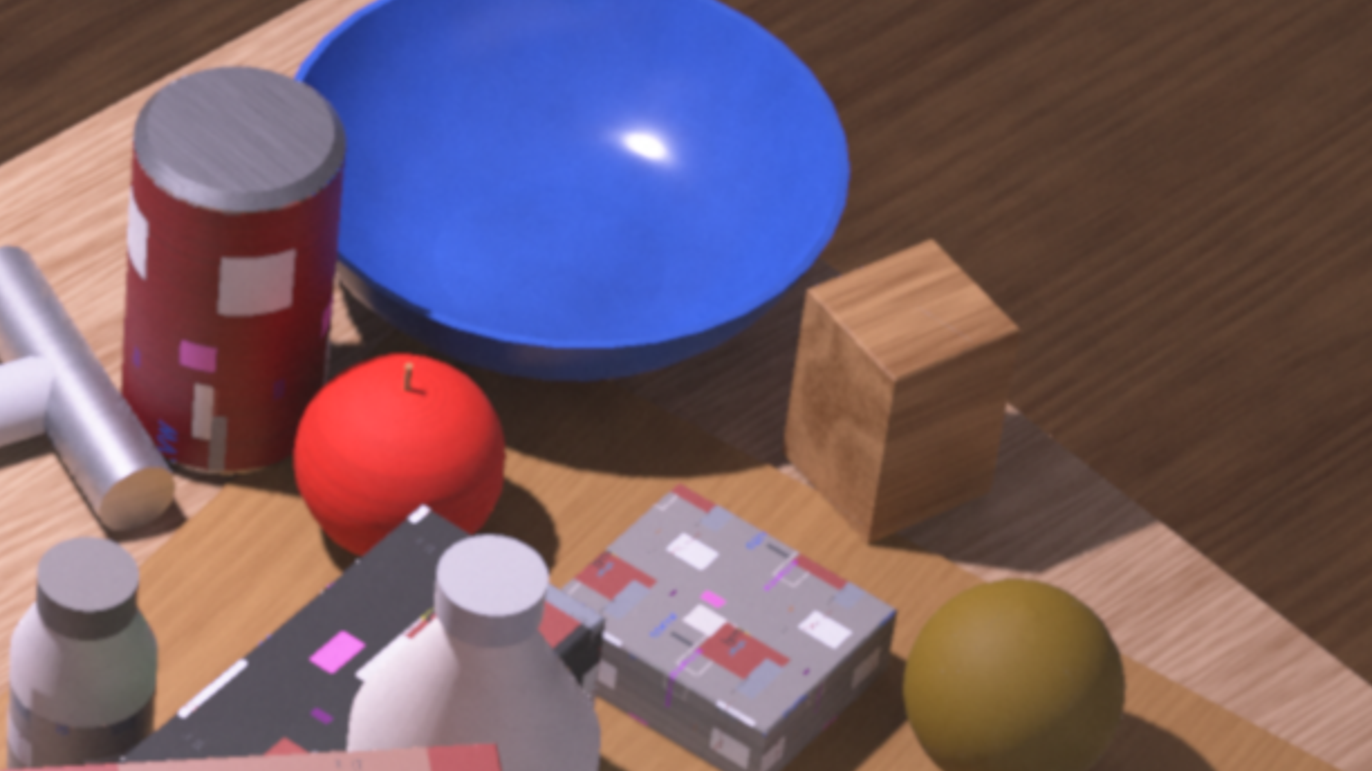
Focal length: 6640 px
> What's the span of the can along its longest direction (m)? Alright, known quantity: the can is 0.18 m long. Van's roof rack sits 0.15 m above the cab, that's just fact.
0.18 m.
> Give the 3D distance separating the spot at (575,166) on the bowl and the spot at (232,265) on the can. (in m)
Approximately 0.29 m.
